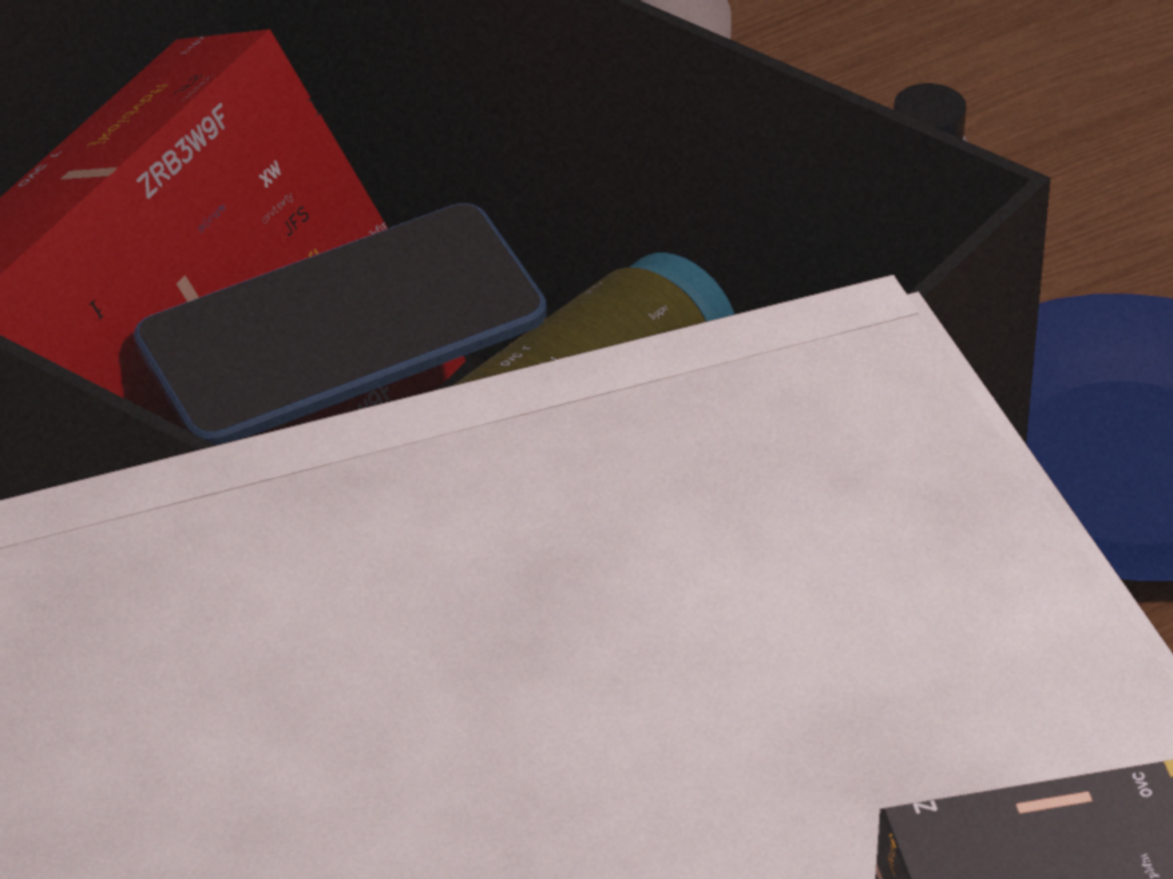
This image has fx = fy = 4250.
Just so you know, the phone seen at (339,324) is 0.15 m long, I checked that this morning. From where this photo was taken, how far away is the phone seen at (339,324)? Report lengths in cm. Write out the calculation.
Physical size = 15.0 cm, as given
Edges: (162, 390), (515, 257)
Size in the image = √((515 − 162)² + (390 − 257)²) = 377 px
Depth = focal length × physical size ÷ size in the image = 4250 × 15.0 ÷ 377 = 169.1 cm
